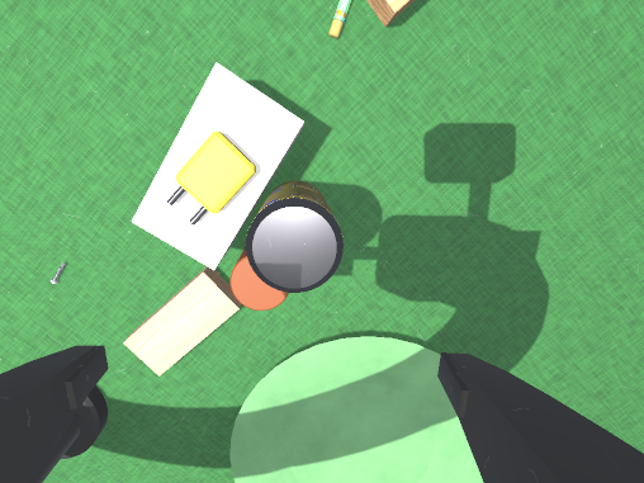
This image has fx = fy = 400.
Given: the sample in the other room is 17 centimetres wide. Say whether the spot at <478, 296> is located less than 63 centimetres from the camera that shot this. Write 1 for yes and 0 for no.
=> 1
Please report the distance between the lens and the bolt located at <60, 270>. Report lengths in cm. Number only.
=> 33.6
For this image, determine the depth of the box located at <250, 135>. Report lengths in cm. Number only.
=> 26
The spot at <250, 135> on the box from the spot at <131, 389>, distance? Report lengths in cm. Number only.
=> 27.7
